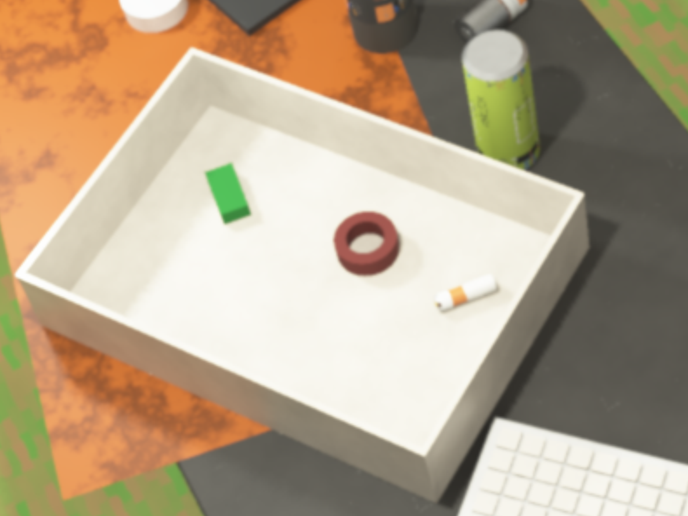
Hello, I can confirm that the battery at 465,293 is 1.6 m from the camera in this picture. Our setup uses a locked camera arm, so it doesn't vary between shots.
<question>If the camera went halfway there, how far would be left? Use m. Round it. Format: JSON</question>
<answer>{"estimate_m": 0.8}</answer>
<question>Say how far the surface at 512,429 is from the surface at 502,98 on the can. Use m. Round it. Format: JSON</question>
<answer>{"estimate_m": 0.3}</answer>
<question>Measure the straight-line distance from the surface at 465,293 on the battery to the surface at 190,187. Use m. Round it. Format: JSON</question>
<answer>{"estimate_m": 0.3}</answer>
